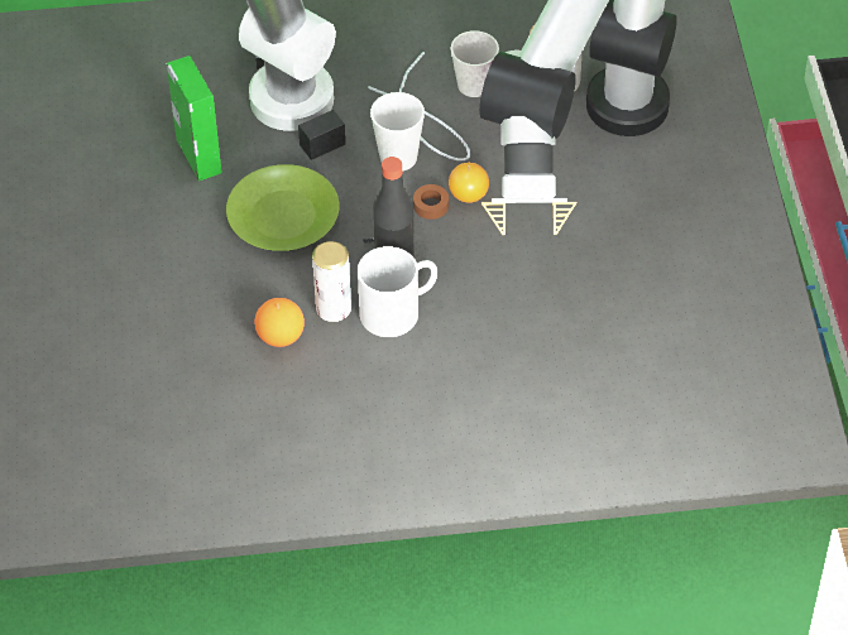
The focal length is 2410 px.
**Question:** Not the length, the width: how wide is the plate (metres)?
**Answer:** 0.17

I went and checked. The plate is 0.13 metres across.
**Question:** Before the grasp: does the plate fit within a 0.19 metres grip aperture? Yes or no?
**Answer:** yes

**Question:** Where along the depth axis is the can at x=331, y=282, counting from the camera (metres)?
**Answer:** 2.67

